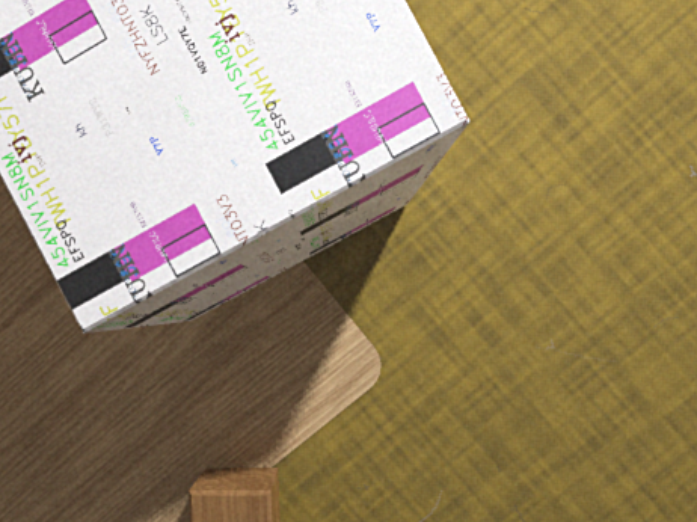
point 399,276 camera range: 207 millimetres.
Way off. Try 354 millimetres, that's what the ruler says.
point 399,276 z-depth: 354 millimetres.
